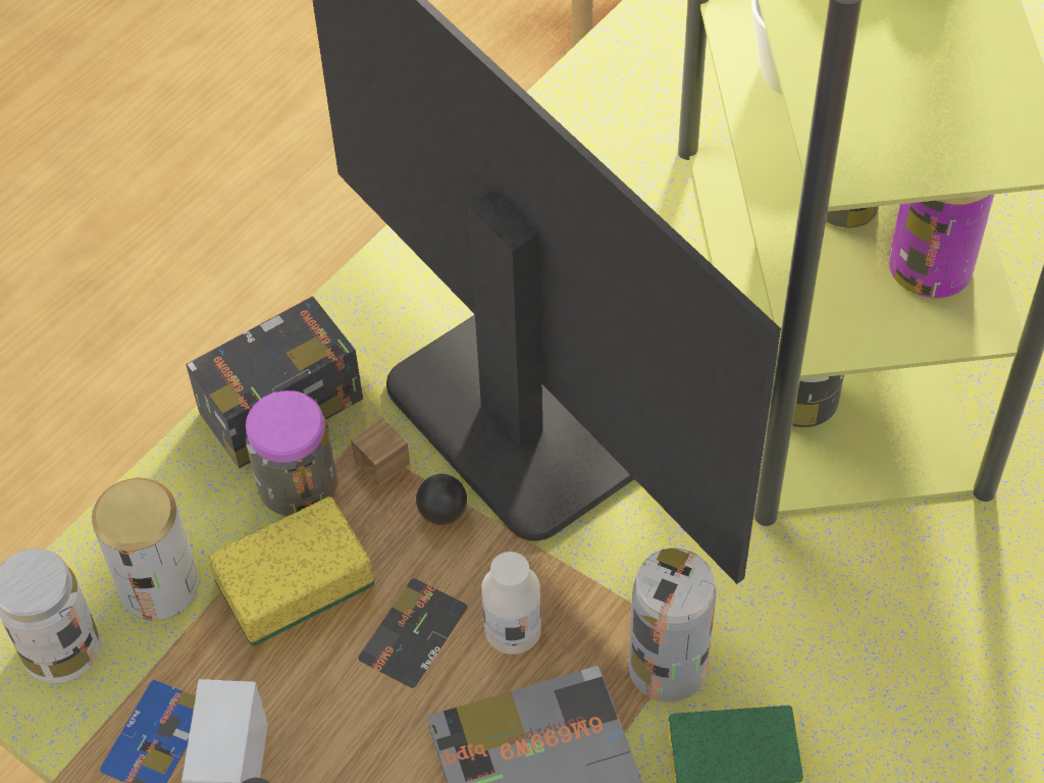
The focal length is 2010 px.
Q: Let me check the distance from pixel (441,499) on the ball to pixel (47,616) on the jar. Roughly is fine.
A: ~0.3m.
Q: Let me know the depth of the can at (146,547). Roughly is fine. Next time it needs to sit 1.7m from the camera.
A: ~1.5m.
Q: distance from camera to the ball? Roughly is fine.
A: ~1.7m.
